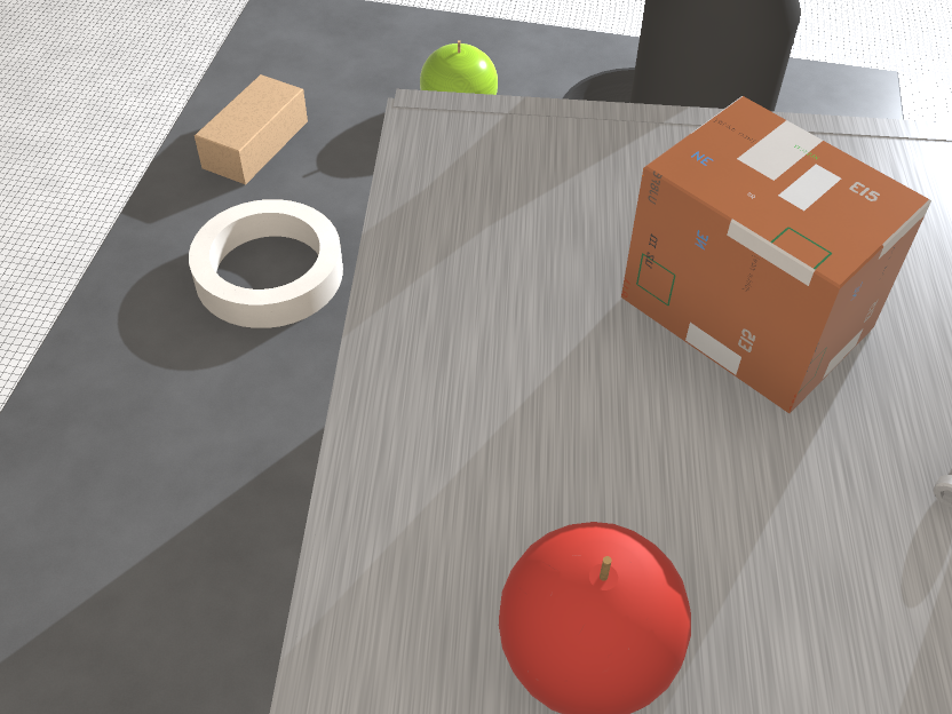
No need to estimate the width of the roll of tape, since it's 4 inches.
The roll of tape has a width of 4 inches.
